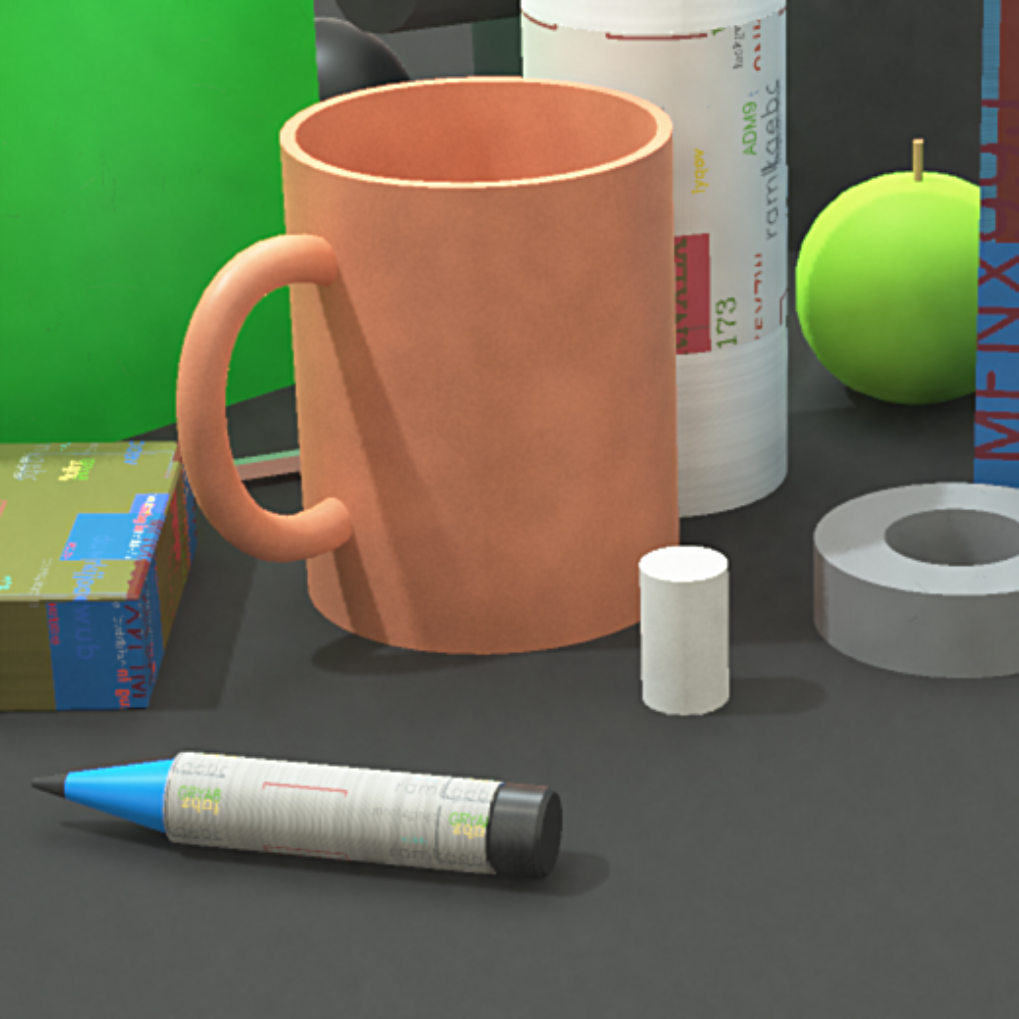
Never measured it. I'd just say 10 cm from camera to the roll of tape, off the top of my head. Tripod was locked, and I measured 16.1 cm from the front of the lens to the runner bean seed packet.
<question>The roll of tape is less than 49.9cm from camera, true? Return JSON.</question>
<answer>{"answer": false}</answer>
